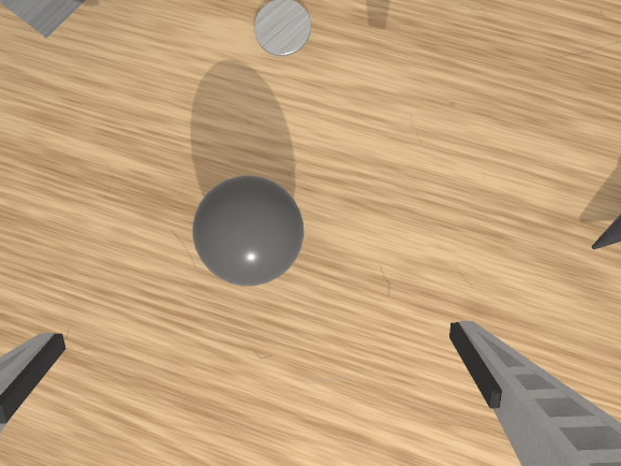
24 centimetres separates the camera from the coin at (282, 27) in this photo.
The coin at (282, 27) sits 24 centimetres from the camera.
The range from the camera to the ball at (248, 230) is 18.7 centimetres.
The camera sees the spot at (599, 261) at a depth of 22.6 centimetres.
